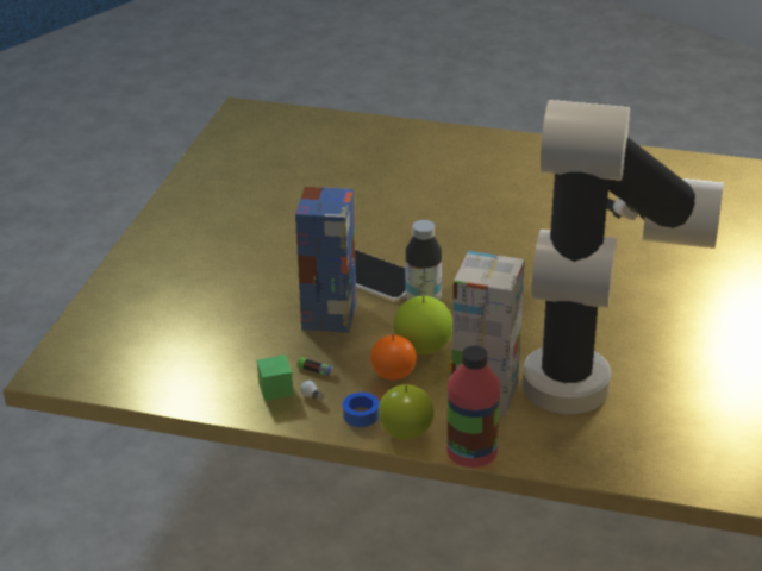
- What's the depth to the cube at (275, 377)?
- Around 1.92 meters.
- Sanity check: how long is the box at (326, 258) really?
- Around 0.2 meters.
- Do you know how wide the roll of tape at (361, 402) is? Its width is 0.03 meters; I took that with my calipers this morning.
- 0.03 meters.
